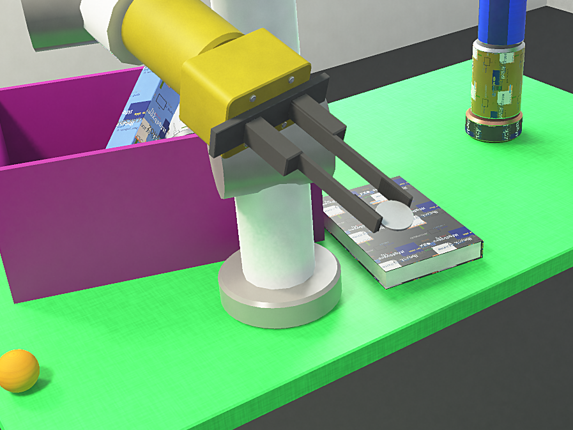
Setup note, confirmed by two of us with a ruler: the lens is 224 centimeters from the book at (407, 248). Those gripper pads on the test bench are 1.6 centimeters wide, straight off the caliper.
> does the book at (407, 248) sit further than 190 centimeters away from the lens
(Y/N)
Y
